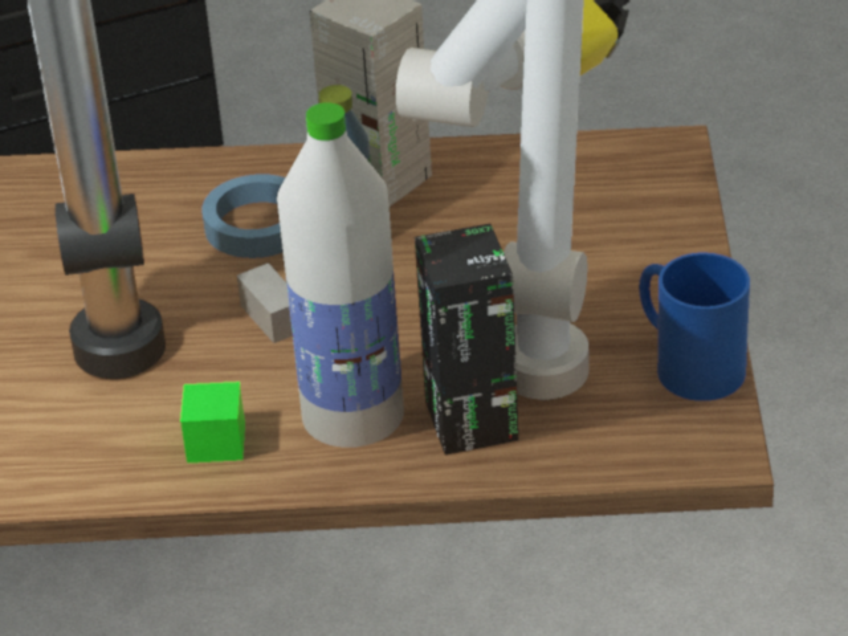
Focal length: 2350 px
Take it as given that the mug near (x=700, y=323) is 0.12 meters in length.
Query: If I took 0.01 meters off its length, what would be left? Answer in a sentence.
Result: It works out to 0.11 meters.
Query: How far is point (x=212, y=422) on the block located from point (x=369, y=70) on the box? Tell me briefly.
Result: 0.37 meters
